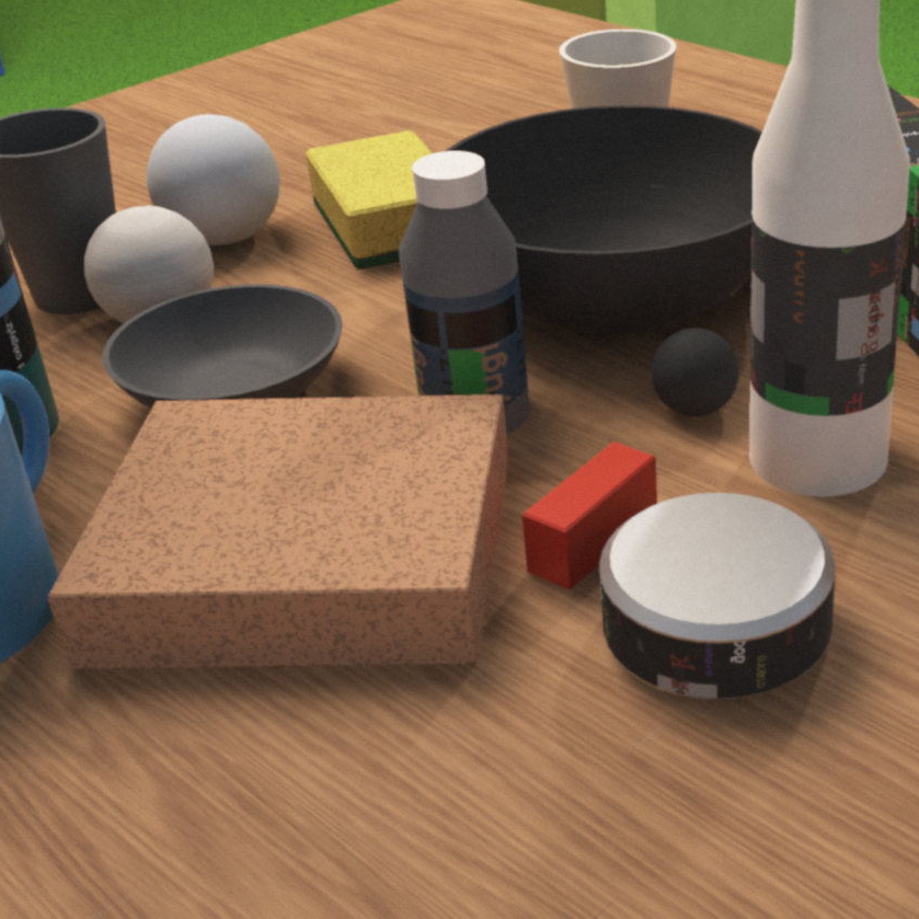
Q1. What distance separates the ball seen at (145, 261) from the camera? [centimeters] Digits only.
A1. 71.5

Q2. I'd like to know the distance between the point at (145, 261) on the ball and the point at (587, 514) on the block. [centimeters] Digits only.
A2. 29.5

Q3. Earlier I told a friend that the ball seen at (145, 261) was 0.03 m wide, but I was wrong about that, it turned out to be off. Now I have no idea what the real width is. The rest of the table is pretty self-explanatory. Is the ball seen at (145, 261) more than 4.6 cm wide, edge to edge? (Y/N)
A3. Y

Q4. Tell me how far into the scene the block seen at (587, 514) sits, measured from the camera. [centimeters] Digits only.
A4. 56

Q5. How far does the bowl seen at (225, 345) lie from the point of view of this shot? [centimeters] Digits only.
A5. 72.3

